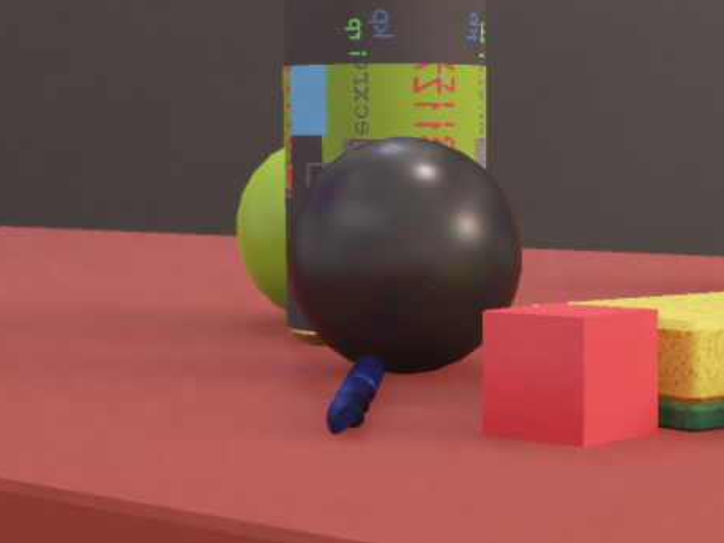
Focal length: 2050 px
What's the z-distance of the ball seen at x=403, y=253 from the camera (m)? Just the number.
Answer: 0.546
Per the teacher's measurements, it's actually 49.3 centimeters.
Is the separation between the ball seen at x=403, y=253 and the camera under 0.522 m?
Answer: Yep
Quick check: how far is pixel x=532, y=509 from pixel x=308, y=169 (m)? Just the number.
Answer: 0.273
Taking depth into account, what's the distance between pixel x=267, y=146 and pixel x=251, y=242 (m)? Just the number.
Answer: 2.477
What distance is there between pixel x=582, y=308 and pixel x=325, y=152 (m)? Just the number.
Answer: 0.185
